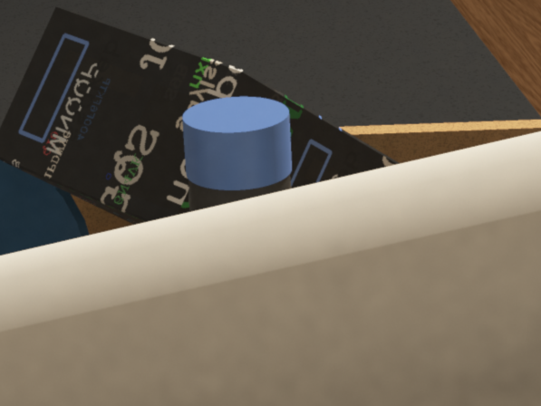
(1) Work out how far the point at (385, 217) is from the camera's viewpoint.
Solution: Roughly 51.6 cm.
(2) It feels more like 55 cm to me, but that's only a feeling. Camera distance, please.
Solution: Roughly 51.6 cm.
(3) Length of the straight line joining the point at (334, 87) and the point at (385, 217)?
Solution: Roughly 87.5 cm.
